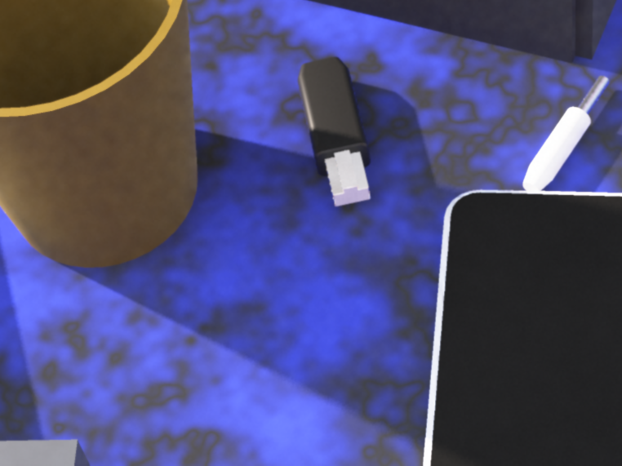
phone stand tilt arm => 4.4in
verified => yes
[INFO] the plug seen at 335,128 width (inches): 0.7
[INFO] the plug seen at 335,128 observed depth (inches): 22.2
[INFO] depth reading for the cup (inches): 22.3
